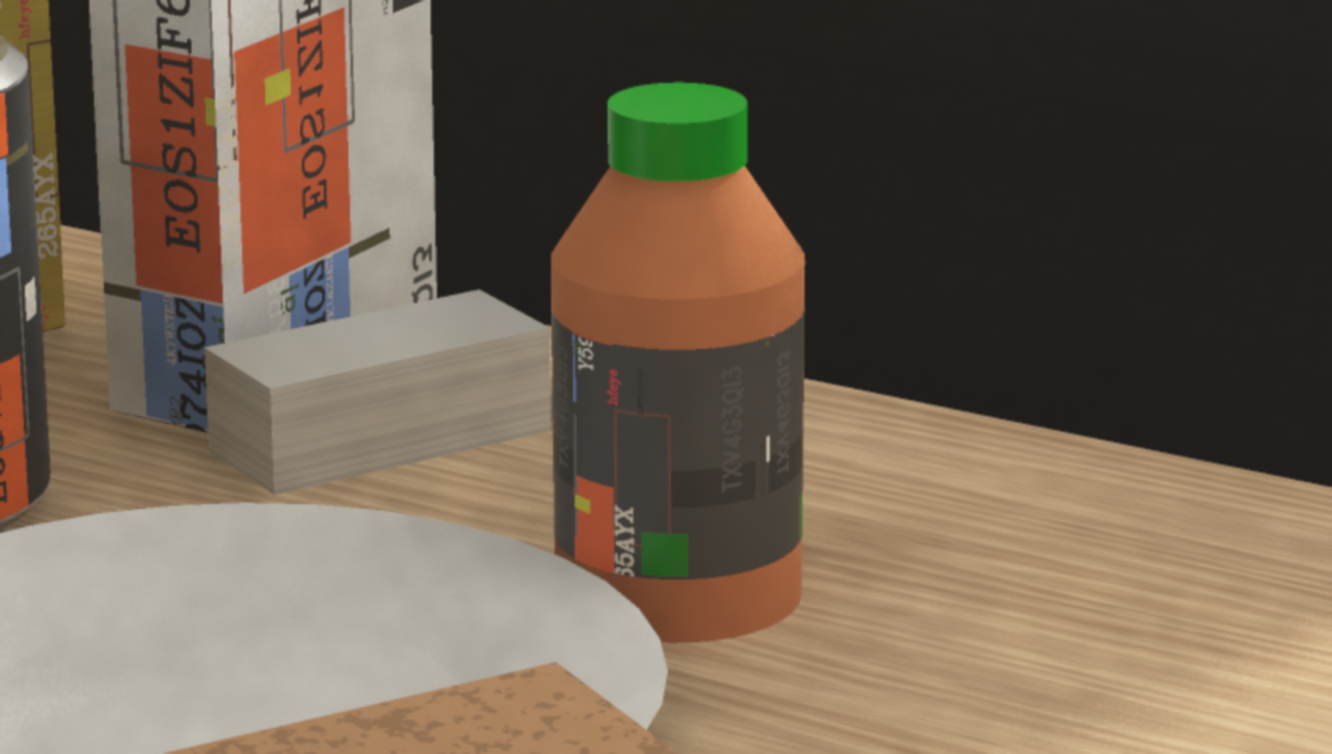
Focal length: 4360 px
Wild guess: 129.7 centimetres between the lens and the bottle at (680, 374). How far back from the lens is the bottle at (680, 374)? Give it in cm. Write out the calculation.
True size ≈ 5.5 cm
Opposite edges: (552, 362), (803, 362)
Size in the image = 803 - 552 = 251 px
Distance from the camera = focal length * true size / size in the image = 4360 * 5.5 / 251 = 95.5 cm
